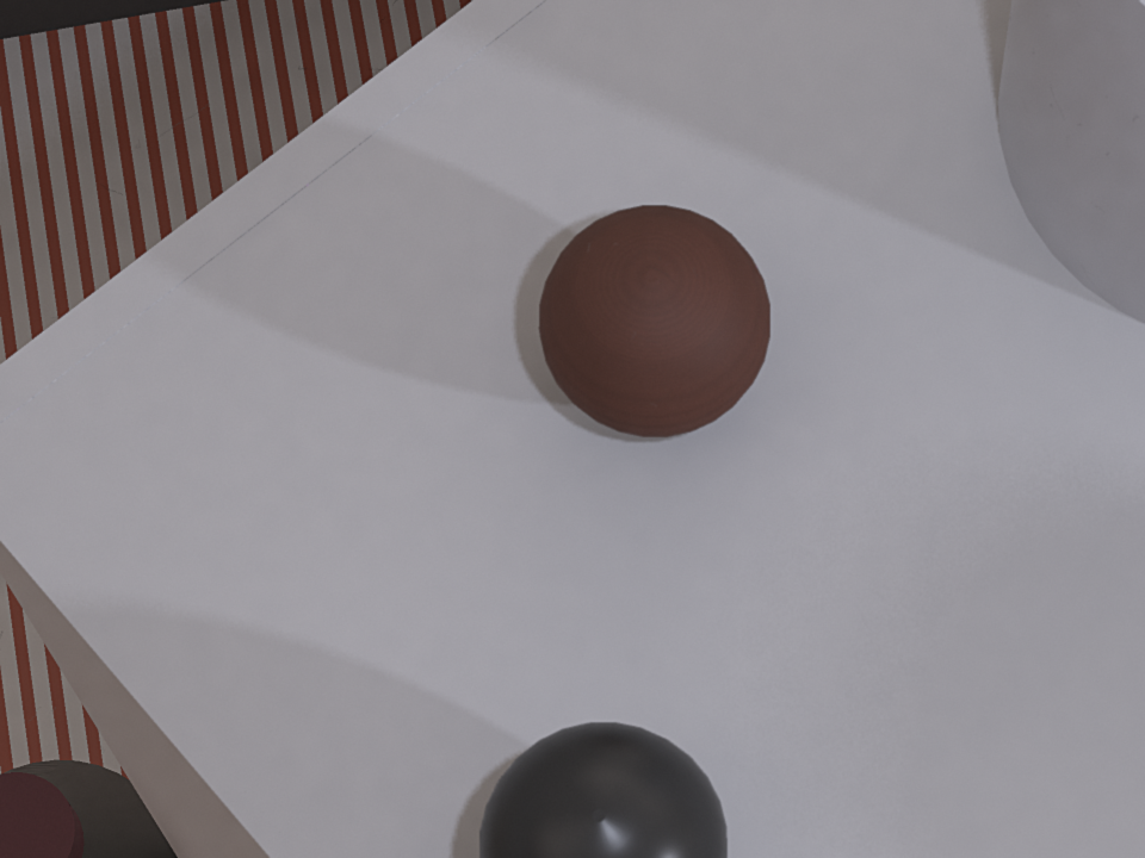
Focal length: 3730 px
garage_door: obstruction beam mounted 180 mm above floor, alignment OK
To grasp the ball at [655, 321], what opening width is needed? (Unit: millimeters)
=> Somewhere near 39 mm.
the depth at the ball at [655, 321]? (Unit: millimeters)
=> Approximately 619 mm.
